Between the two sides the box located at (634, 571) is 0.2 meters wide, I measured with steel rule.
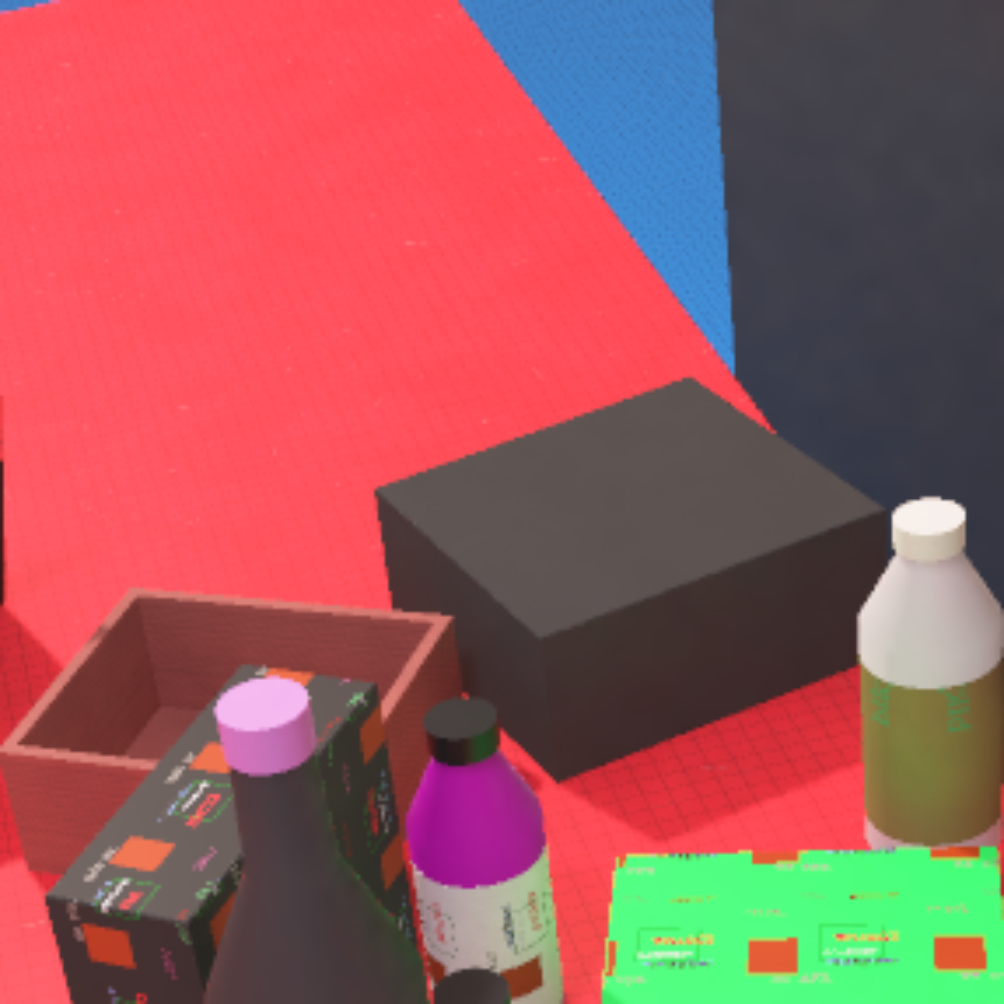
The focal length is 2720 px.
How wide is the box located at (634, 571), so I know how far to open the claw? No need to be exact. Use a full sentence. For the box located at (634, 571), the width is 0.2 meters.
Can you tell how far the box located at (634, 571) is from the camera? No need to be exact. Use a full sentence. In camera coordinates, the box located at (634, 571) has a depth of 1.3 meters.
